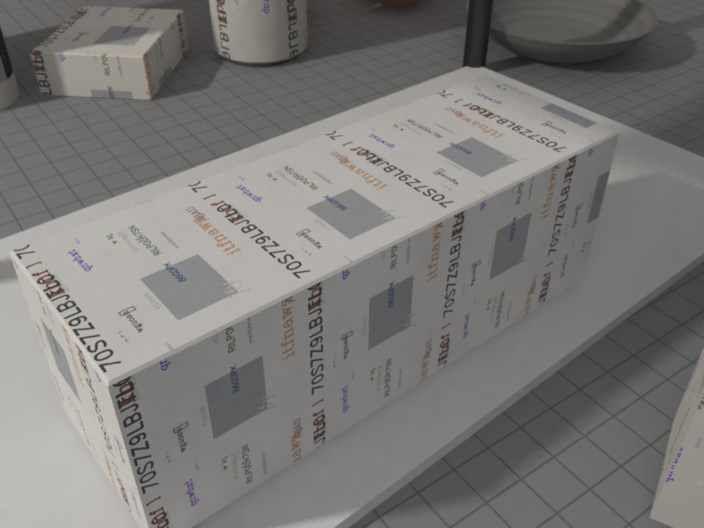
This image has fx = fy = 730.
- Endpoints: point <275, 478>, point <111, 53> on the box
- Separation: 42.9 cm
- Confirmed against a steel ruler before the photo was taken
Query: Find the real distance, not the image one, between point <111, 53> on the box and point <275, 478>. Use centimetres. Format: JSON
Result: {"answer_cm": 42.9}
